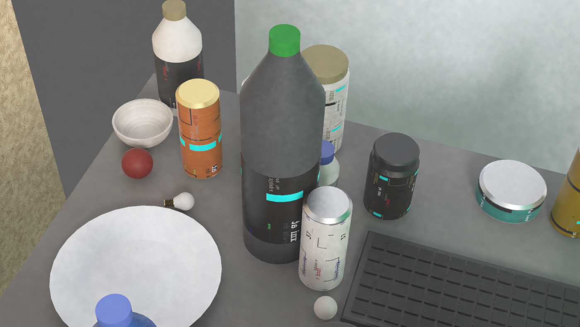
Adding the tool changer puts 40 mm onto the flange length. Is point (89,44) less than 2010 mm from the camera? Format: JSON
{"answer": false}
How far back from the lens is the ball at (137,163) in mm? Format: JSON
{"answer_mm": 1000}
